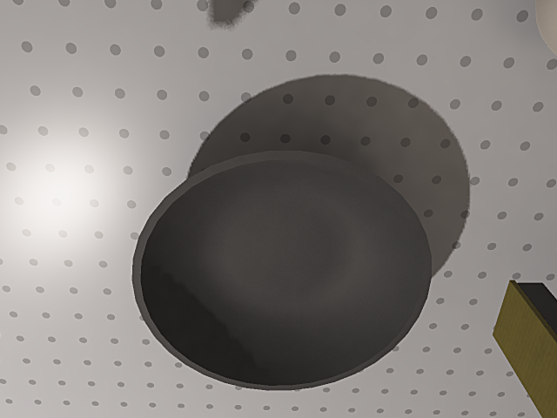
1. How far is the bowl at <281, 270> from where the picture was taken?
0.193 m
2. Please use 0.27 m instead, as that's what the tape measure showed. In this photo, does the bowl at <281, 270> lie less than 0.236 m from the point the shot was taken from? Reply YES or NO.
NO
